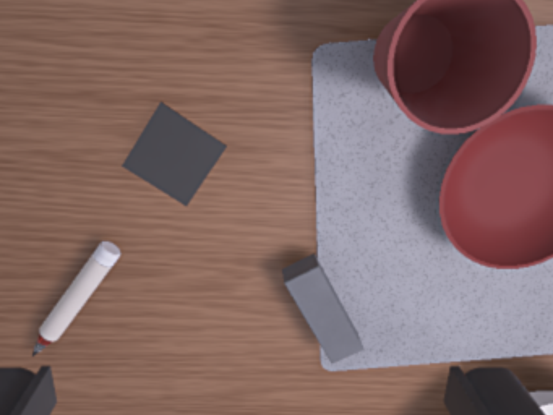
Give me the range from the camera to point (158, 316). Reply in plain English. I'd say 0.415 m.
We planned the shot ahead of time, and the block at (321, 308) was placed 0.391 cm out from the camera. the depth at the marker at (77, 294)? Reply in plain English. Close to 0.383 m.
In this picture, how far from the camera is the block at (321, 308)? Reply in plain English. 0.391 cm can't be right. It looks like about 0.391 m.
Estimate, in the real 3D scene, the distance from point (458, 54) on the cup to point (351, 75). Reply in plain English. That's roughly 0.073 m.
